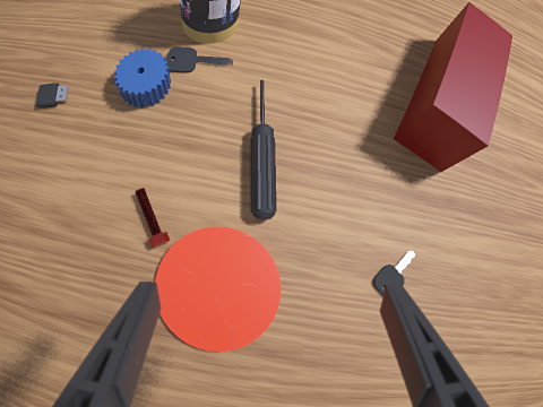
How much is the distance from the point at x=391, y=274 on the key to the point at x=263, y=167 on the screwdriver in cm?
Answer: ~12.8 centimeters
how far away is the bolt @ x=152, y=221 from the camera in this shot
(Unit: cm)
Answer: ~25.3 centimeters
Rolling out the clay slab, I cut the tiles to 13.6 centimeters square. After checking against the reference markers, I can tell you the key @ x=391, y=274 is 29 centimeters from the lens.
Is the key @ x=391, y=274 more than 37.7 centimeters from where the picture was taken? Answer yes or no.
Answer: no
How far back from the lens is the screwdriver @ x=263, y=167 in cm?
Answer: ~27.8 centimeters
